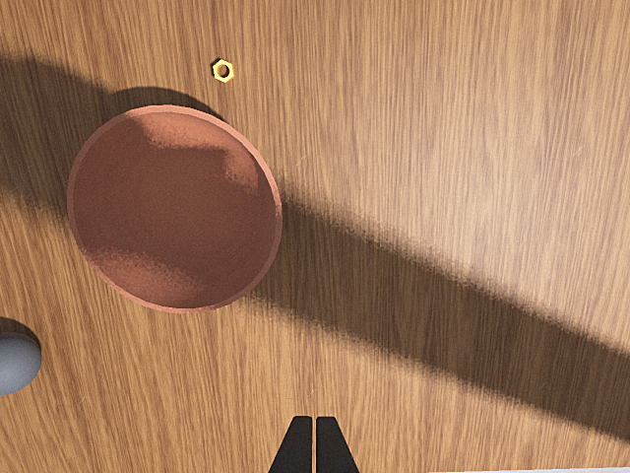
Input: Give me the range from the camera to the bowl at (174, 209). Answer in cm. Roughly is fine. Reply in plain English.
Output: I'd estimate 23 centimeters.
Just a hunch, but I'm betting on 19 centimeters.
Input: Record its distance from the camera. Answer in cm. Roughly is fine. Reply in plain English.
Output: About 23 centimeters from the camera.
